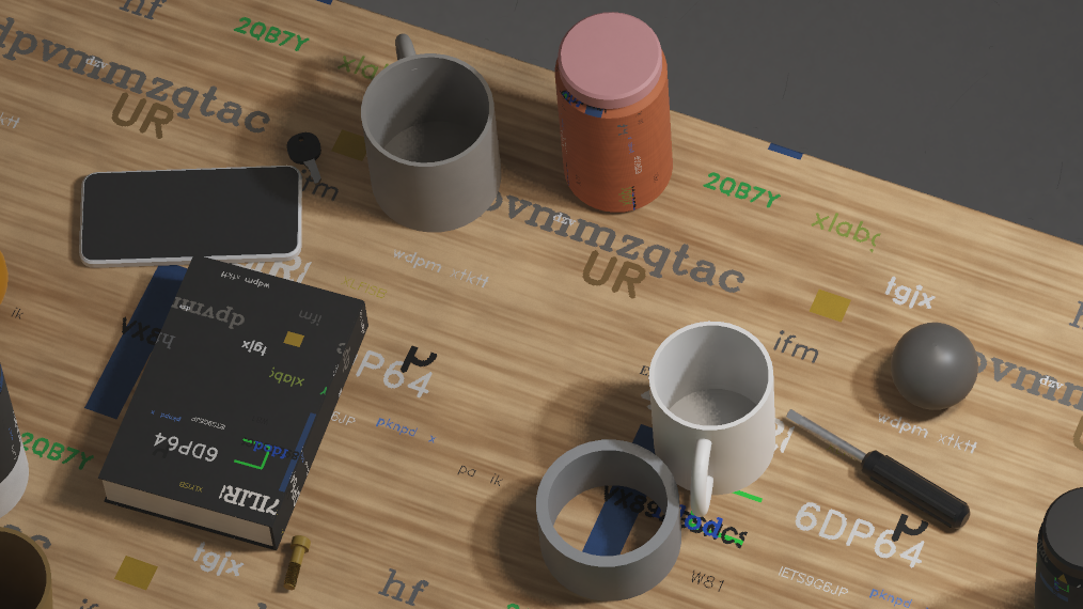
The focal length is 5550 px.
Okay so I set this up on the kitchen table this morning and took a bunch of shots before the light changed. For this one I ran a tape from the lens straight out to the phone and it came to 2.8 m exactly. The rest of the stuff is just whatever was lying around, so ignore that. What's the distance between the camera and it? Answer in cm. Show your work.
Distance from the camera ≈ 280.0 cm (given)
Answer: 280.0 cm
